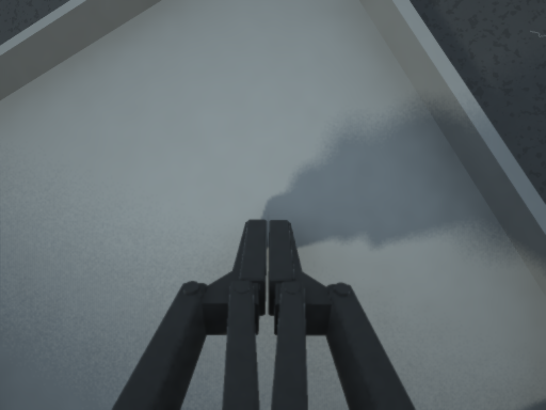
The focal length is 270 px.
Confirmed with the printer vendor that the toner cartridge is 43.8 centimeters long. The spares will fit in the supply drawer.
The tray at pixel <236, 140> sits 13.5 centimeters from the camera.
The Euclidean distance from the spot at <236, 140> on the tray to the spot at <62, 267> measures 11.5 centimeters.
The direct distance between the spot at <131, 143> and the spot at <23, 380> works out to 13.6 centimeters.
